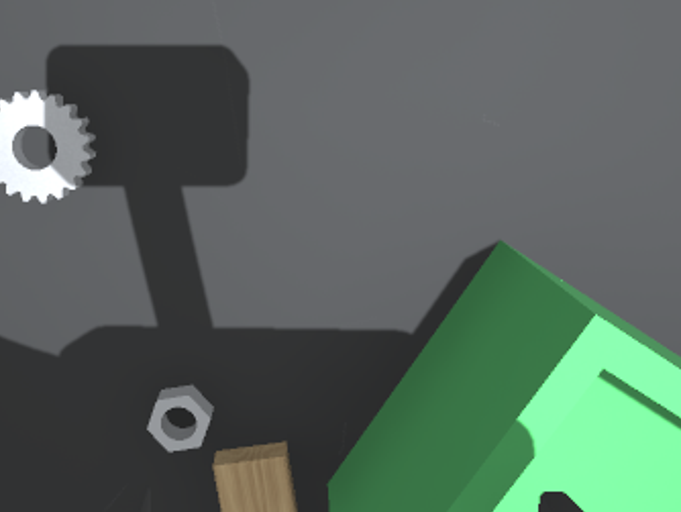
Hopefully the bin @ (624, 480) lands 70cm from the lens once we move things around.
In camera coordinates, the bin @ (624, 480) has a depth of 24cm.
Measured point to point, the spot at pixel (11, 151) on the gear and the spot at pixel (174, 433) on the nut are 9cm apart.
